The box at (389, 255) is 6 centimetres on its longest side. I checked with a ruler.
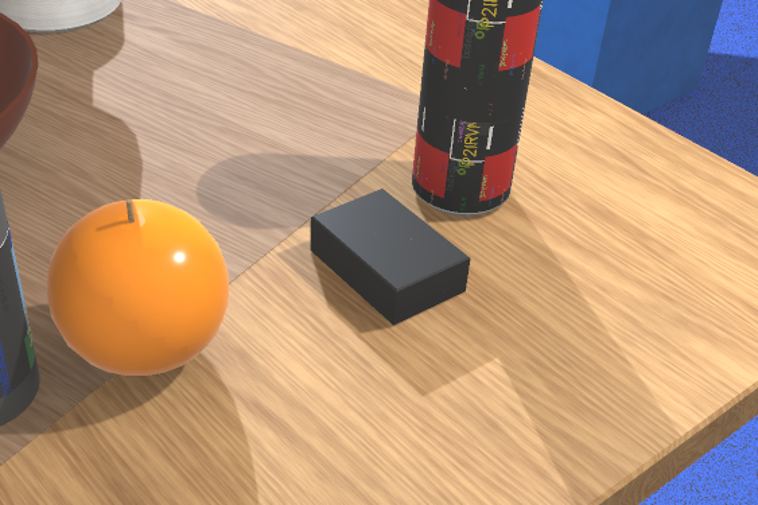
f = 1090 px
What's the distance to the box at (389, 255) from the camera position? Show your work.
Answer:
Physical span = 6.0 cm (given)
Opposite edges: (337, 206), (442, 301)
Span in the image = sqrt((442 - 337)^2 + (301 - 206)^2) = 142 px
Depth = focal length * physical span / span in the image = 1090 * 6.0 / 142 = 46.1 cm
